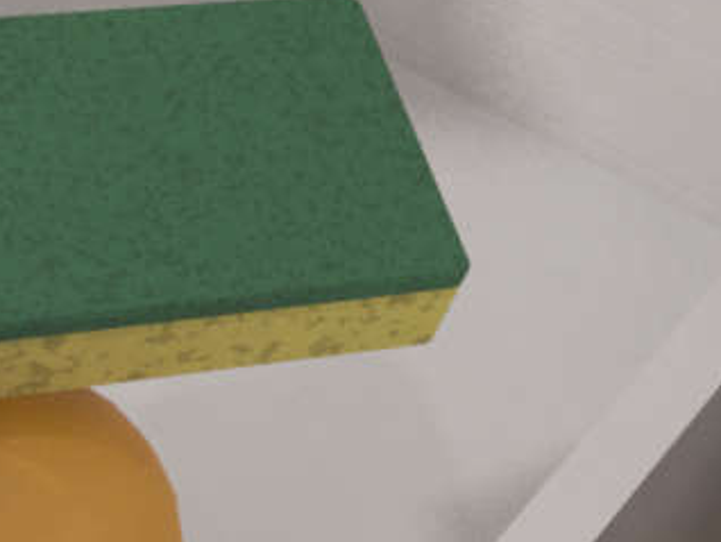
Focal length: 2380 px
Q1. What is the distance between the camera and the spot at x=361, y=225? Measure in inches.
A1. Approx. 18.3 inches

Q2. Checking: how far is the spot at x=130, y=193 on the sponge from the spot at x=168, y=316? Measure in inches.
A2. Approx. 1.1 inches

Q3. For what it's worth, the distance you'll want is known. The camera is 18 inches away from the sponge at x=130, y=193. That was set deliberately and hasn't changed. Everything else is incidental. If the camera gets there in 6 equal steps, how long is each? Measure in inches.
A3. 3 inches

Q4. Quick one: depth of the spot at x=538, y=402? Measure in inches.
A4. Approx. 22.4 inches

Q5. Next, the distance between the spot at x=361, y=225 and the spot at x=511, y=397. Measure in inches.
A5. Approx. 4.5 inches

